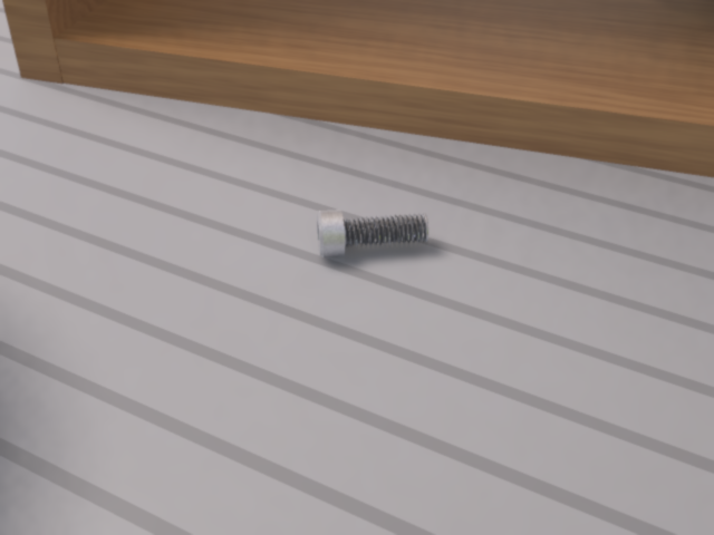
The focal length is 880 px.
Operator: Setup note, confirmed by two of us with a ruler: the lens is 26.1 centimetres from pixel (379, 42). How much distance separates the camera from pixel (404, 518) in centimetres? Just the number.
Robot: 14.4
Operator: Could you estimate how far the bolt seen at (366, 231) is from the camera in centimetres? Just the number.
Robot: 19.7
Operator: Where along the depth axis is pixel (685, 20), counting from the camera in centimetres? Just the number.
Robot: 27.7
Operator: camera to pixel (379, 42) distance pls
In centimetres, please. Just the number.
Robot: 26.1
